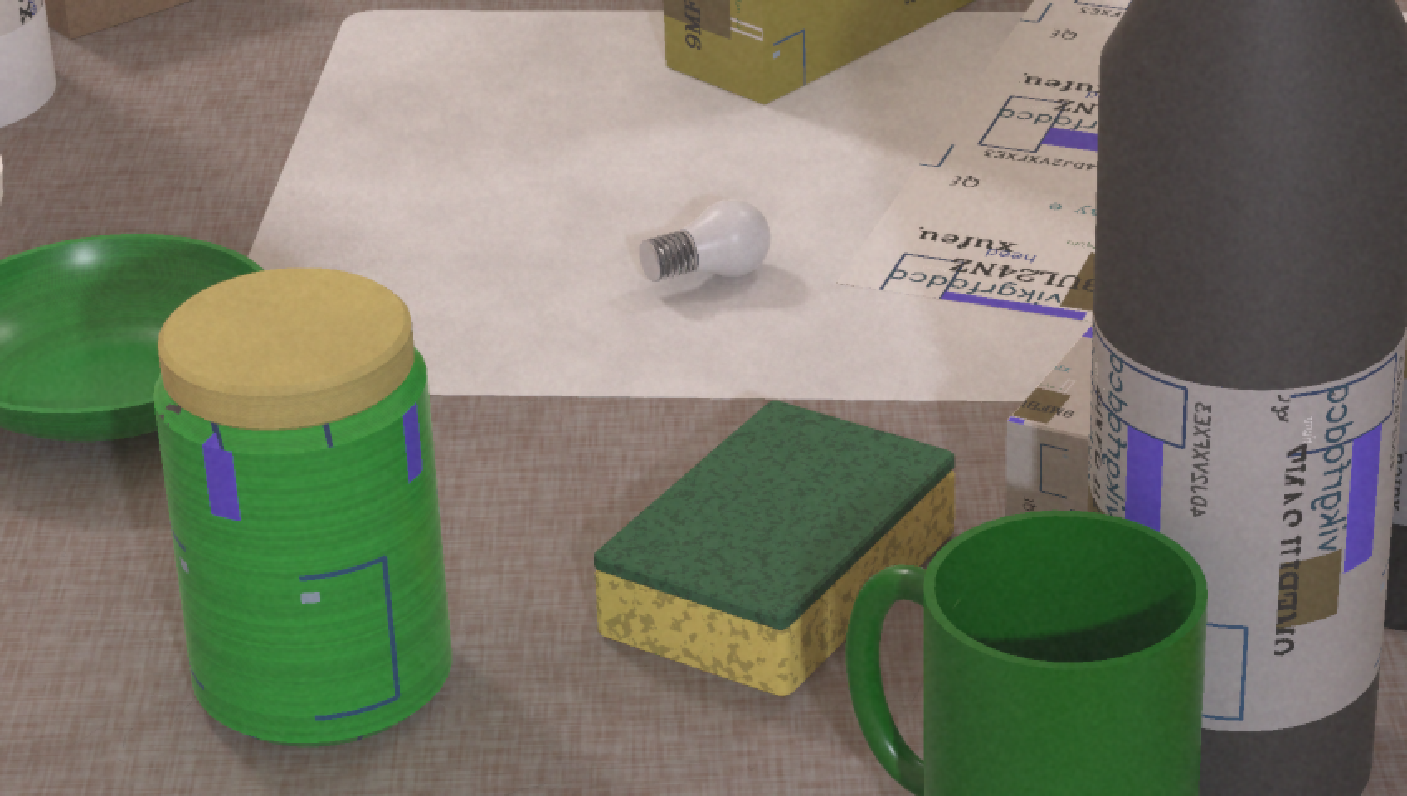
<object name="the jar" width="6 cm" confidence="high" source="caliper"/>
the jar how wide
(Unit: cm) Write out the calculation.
Physical size ≈ 6.0 cm, as given
So the width is 6.0 cm.
